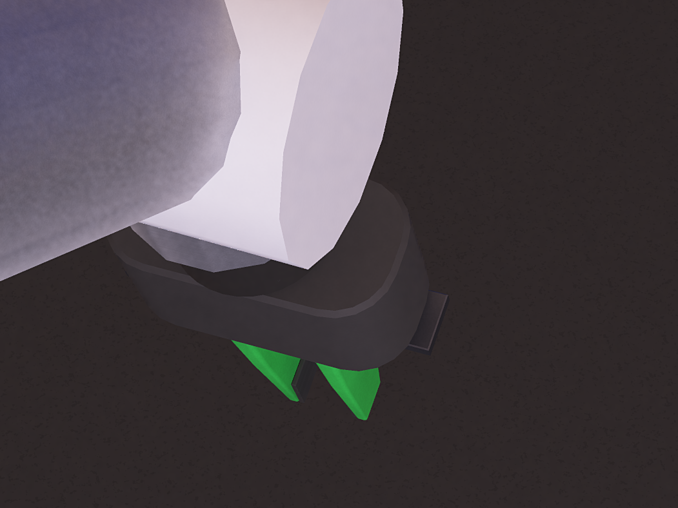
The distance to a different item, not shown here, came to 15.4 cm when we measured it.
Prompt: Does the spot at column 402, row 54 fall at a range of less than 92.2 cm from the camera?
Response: no

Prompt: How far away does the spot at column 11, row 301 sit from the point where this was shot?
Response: 122.2 cm

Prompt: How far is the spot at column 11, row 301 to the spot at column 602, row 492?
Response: 34.3 cm

